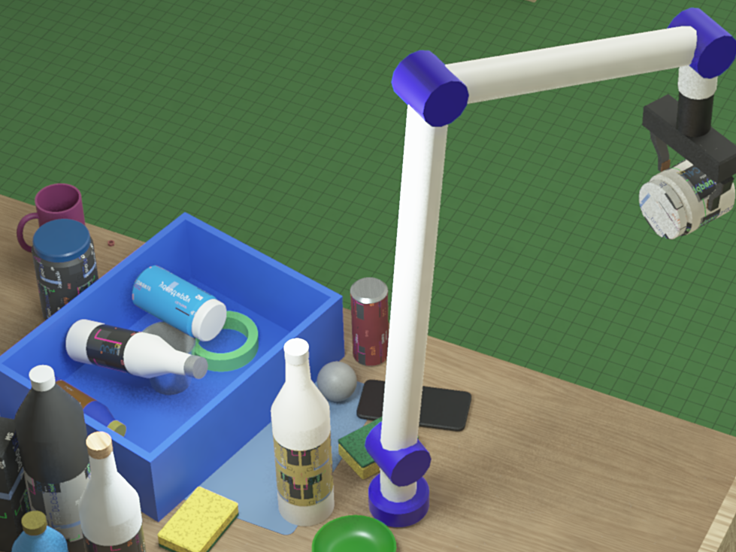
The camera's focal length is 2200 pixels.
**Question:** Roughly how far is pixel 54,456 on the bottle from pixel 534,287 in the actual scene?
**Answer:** The distance from pixel 54,456 on the bottle to pixel 534,287 is 179 centimetres.

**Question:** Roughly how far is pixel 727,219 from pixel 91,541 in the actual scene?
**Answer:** The straight-line distance between pixel 727,219 and pixel 91,541 is 214 centimetres.

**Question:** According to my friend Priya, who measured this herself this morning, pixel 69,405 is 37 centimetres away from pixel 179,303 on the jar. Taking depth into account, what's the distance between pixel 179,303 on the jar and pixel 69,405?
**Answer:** In the real scene, pixel 179,303 on the jar and pixel 69,405 are separated by 37 centimetres, point to point.

